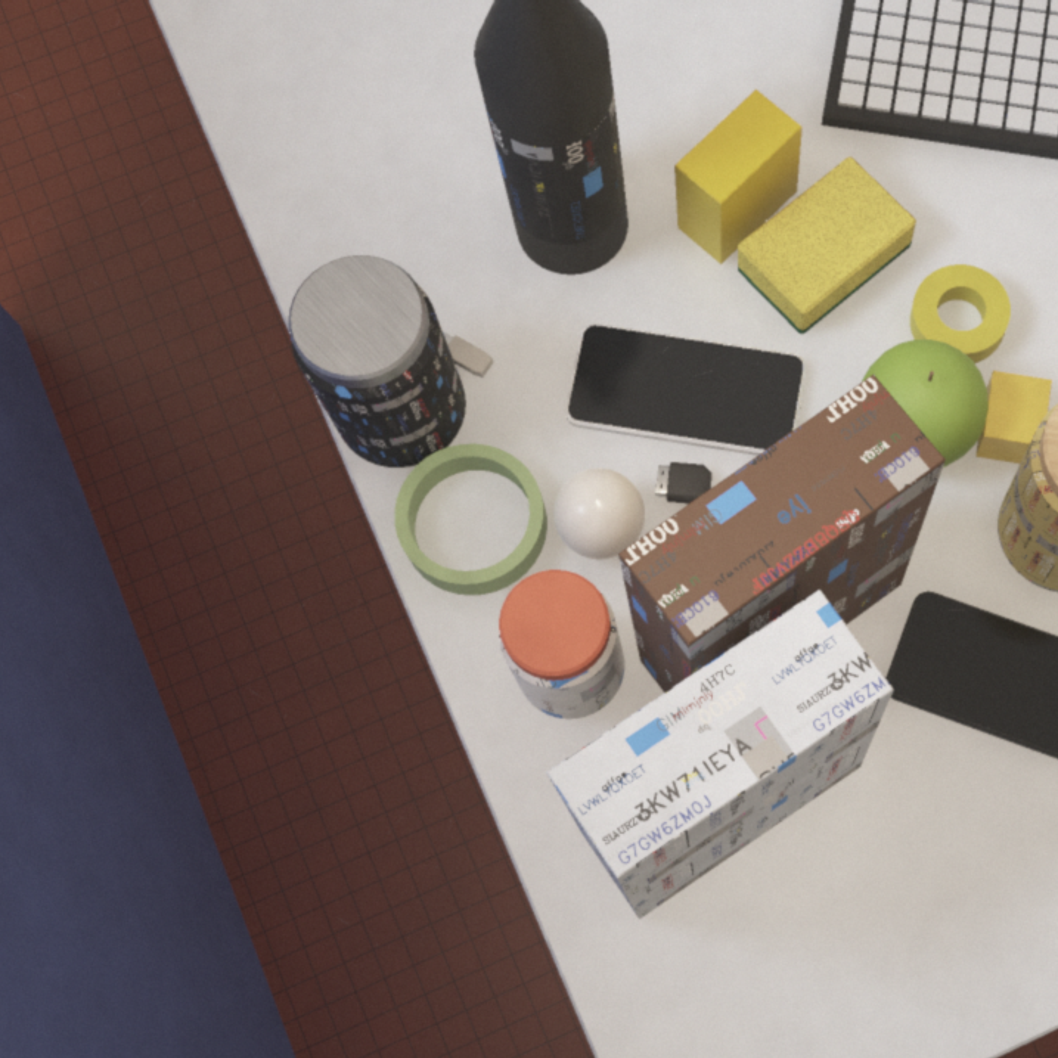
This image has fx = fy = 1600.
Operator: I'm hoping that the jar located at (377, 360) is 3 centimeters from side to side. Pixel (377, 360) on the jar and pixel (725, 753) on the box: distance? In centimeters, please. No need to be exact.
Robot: Approx. 32 centimeters.
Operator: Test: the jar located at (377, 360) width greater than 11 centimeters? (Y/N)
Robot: N.
